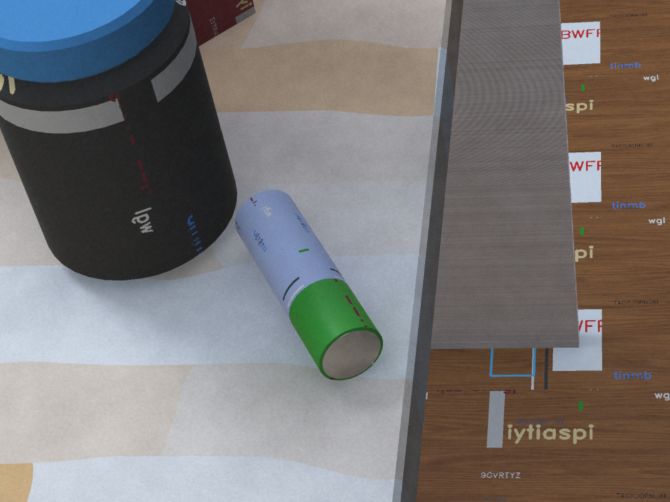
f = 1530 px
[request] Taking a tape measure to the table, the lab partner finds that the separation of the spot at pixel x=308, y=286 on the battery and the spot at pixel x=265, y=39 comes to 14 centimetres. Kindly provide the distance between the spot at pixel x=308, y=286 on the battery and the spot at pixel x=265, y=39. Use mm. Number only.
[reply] 140
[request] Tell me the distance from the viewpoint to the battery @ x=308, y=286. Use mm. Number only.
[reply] 416
